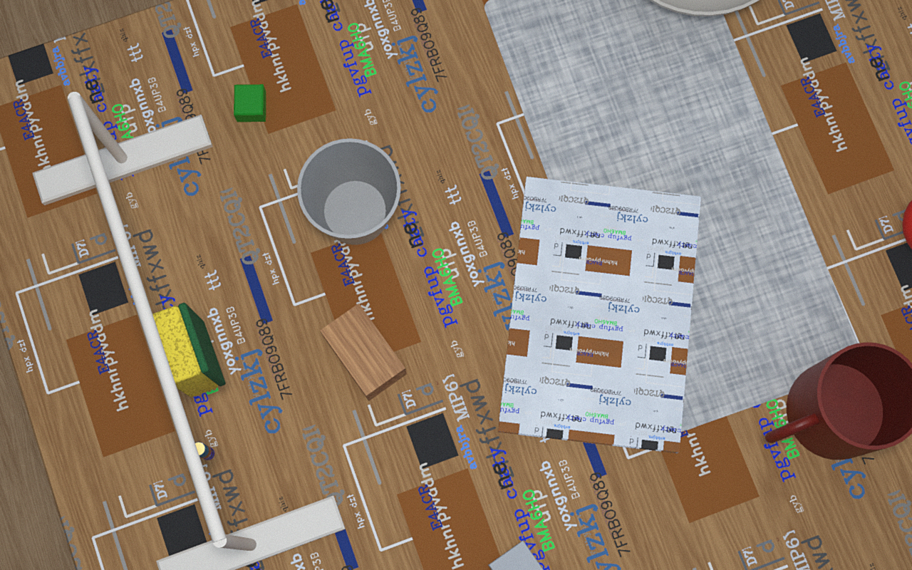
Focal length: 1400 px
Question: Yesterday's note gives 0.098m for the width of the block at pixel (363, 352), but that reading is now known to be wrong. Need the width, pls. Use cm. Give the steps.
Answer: Distance from the camera ≈ 120.5 cm
Edges: (344, 365), (383, 338)
Size in pixels = √((383 − 344)² + (365 − 338)²) = 47 px
Physical size = distance from the camera × size in pixels / focal length = 120.5 × 47 / 1400 = 4.0 cm
